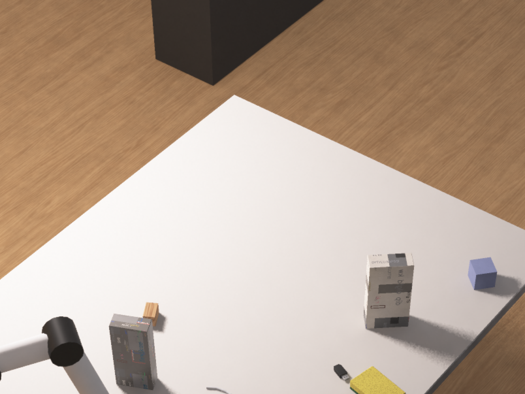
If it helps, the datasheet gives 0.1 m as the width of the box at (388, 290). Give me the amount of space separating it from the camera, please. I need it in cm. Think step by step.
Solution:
Real span ≈ 10.0 cm (from the question)
Edges: (365, 289), (410, 292)
Apparent span = √((410 - 365)² + (292 - 289)²) = 45 px
Focal length ≈ 1370 px
Distance from the camera = focal length × real span / apparent span = 1370 × 10.0 / 45 = 304.4 cm
